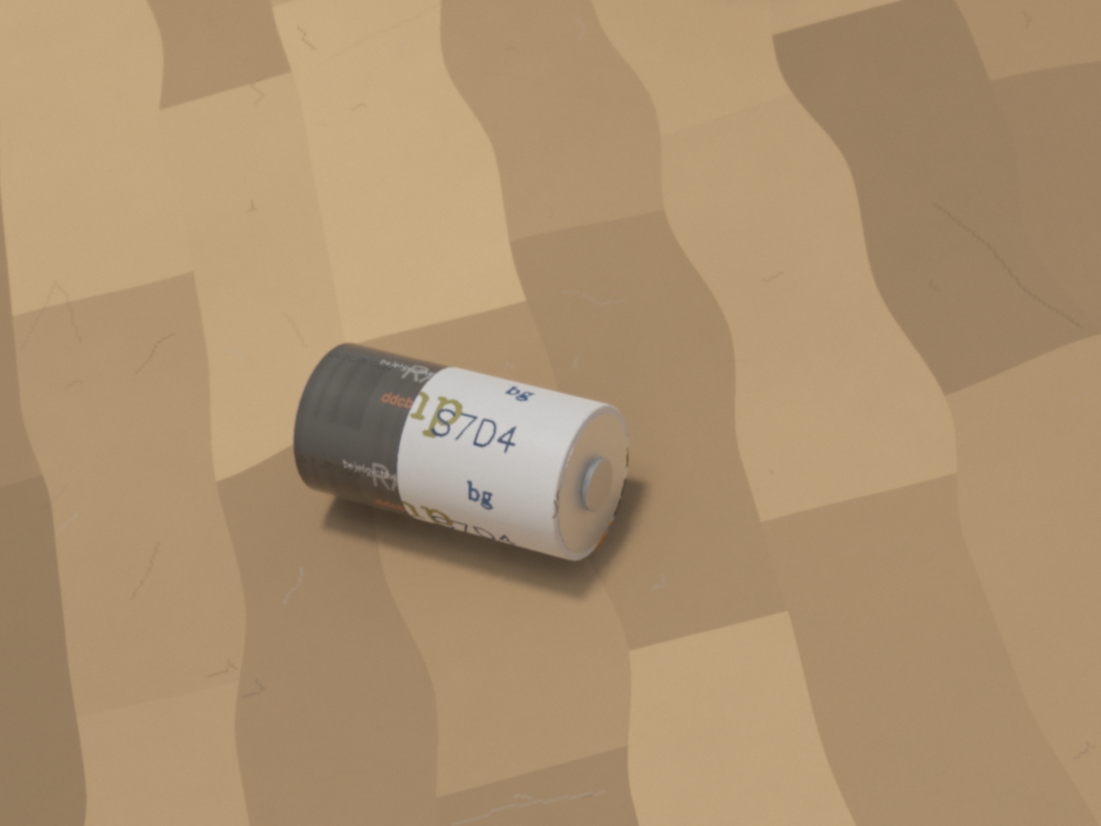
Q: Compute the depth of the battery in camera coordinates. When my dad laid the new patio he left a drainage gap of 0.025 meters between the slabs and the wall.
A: around 0.466 meters
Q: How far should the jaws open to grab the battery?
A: around 0.025 meters
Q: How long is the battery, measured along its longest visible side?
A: around 0.055 meters
